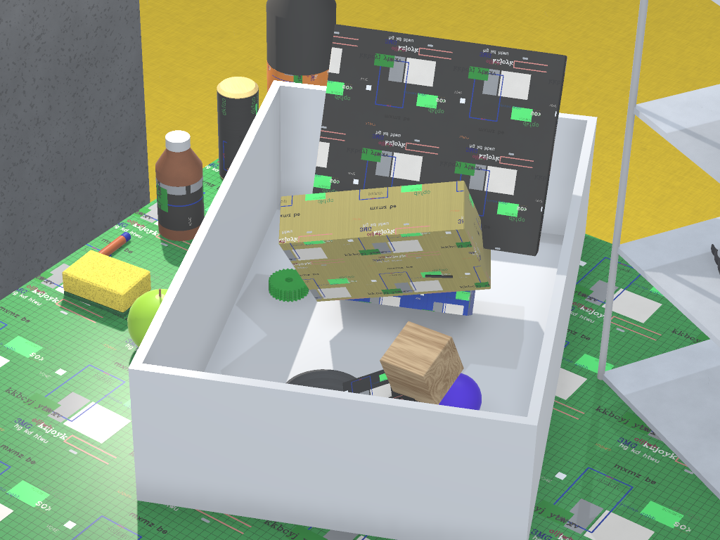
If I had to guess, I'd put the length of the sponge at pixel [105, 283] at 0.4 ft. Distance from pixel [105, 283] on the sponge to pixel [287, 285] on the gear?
~0.7 ft
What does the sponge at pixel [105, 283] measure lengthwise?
That's around 0.3 ft.
